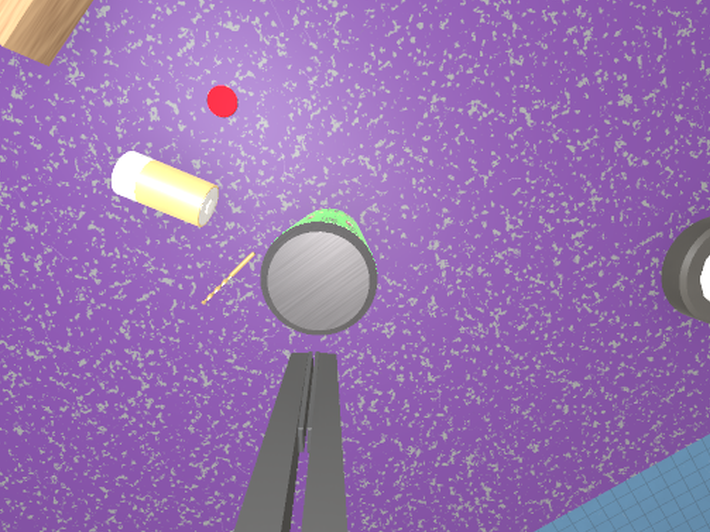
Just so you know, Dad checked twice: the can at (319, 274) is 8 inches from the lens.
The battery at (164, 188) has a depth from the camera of 12 inches.
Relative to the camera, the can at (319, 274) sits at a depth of 8 inches.
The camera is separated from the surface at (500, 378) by 16 inches.
